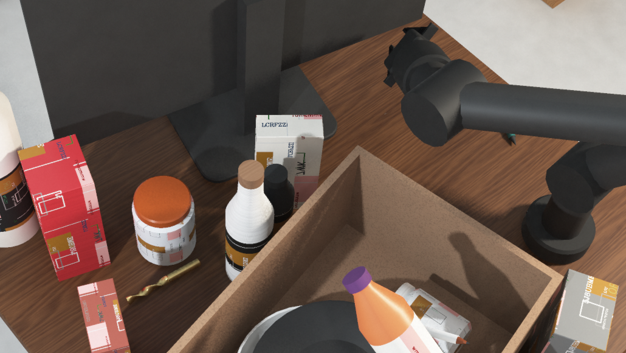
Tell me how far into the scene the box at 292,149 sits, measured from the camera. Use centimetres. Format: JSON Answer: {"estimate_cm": 124.8}
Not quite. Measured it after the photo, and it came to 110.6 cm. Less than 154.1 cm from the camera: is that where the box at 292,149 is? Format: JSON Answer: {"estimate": true}
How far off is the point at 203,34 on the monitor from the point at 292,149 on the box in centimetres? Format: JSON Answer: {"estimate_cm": 16.3}
